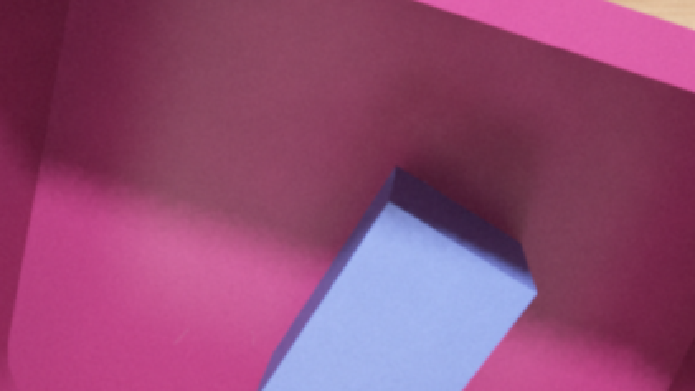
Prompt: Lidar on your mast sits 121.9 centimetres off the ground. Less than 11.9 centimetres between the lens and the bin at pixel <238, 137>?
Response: No

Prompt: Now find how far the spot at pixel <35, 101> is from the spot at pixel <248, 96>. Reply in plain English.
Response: Around 5.2 centimetres.

